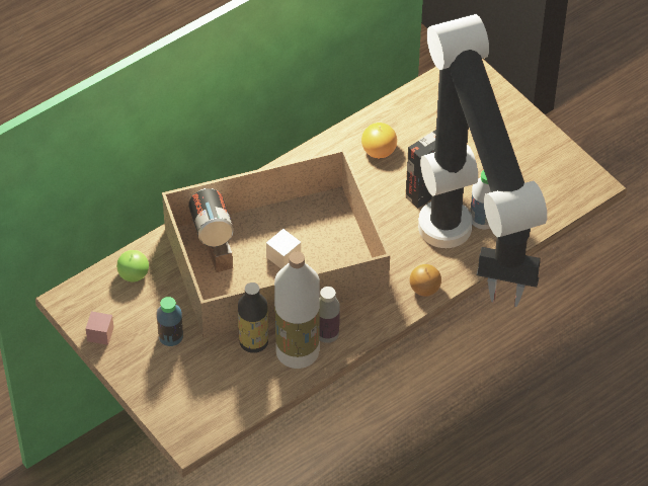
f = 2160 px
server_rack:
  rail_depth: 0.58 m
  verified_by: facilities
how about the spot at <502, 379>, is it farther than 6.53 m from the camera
no
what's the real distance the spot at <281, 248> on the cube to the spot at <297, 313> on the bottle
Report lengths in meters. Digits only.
0.3
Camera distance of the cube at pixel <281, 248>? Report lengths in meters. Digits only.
4.5
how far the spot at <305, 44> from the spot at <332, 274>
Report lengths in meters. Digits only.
0.68
